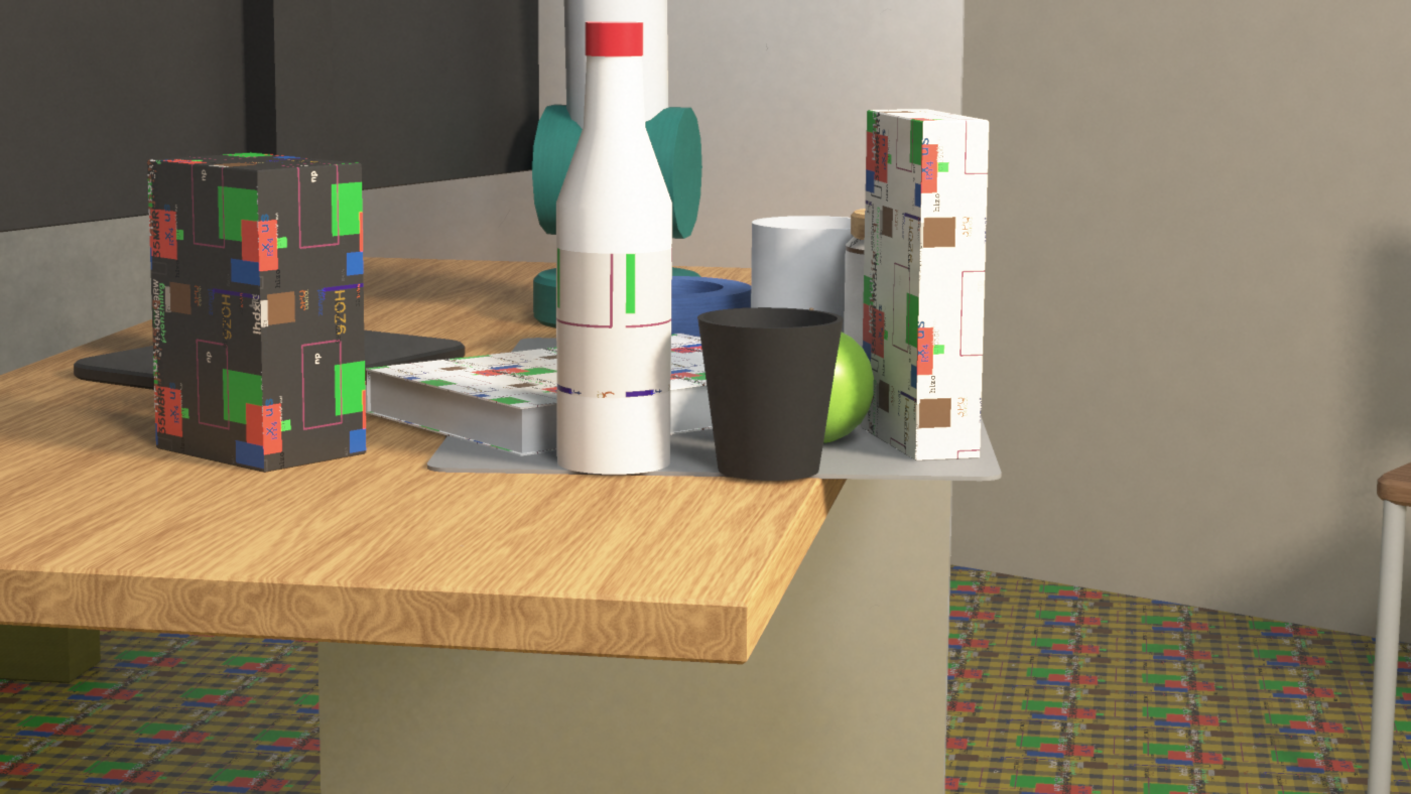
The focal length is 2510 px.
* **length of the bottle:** 0.23 metres.
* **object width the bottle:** 0.06 metres.
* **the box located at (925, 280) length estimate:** 0.19 metres.
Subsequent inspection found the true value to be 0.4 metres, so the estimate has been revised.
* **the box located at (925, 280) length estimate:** 0.4 metres.
